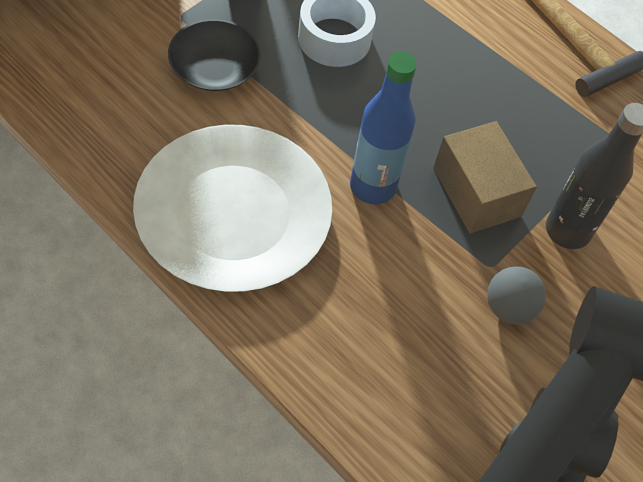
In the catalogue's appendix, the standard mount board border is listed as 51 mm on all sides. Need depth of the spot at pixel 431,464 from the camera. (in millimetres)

1012 mm

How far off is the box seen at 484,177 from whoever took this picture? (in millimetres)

1127 mm

